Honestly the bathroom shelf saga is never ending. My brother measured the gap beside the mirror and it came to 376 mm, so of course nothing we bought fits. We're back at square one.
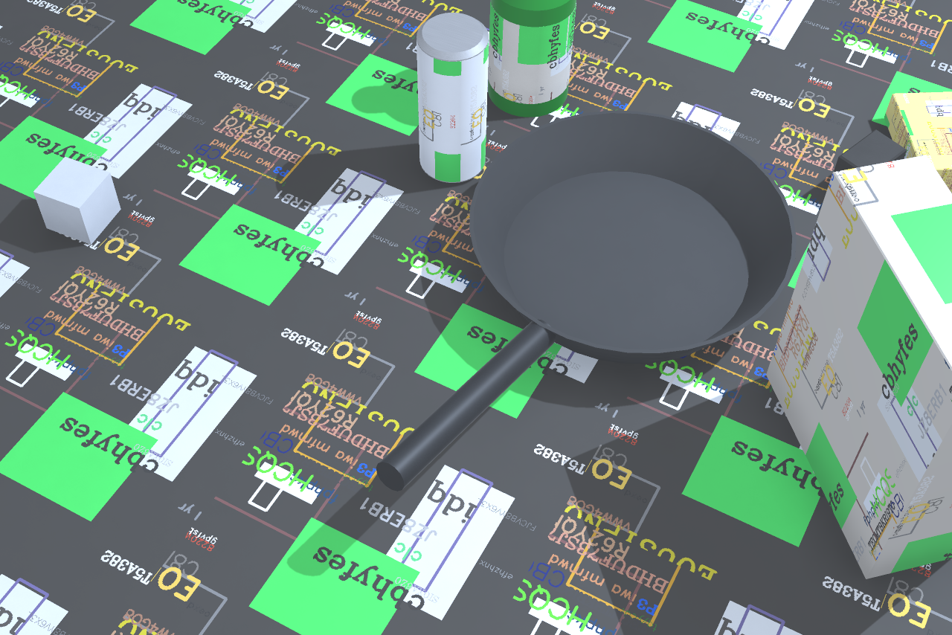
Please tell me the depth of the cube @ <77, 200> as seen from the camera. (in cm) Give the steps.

True span ≈ 5.6 cm
Edges: (48, 175), (107, 224)
Span in pixels = √((107 − 48)² + (224 − 175)²) = 77 px
Focal length ≈ 1290 px
Depth = focal length × true span / span in pixels = 1290 × 5.6 / 77 = 93.8 cm
